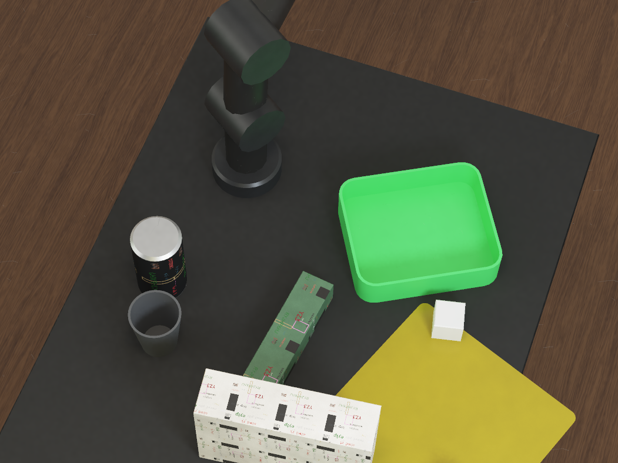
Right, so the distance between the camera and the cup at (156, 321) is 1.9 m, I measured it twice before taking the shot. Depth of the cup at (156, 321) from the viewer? It's 1.9 m away.
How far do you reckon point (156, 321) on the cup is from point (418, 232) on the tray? 0.37 m
